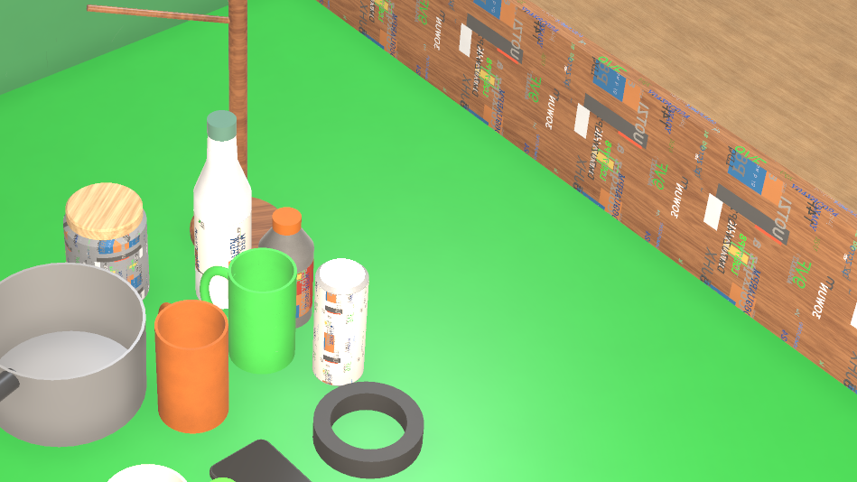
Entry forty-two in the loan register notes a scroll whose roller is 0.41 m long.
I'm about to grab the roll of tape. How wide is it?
0.11 m
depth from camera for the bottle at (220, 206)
1.85 m
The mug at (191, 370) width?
0.07 m
